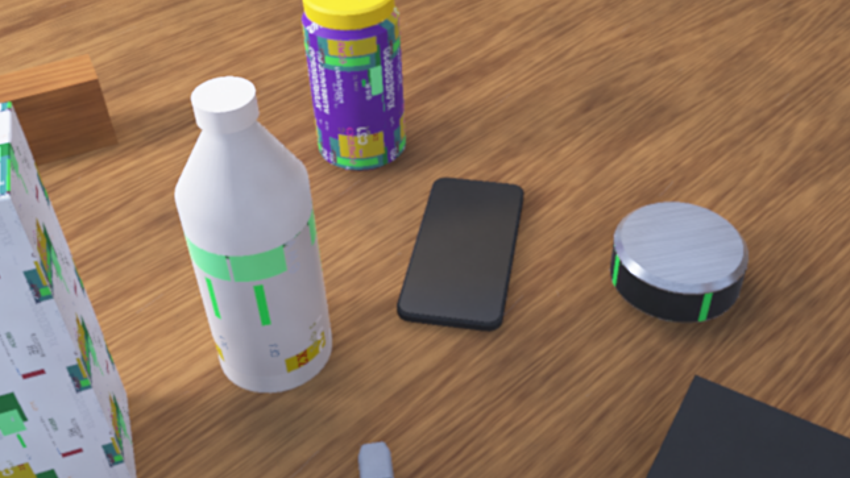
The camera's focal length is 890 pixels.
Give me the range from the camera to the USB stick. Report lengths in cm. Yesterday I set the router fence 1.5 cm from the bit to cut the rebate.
47.5 cm.
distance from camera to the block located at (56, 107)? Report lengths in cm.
67.3 cm.
